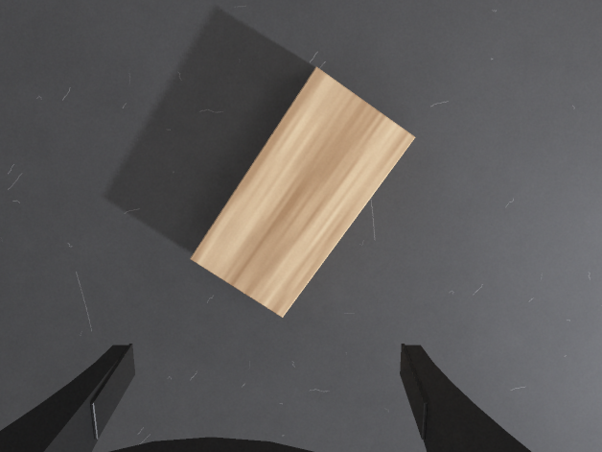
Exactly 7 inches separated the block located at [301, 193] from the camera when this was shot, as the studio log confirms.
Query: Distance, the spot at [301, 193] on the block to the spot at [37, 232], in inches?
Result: 4.3
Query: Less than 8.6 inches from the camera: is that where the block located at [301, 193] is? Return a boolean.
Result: True
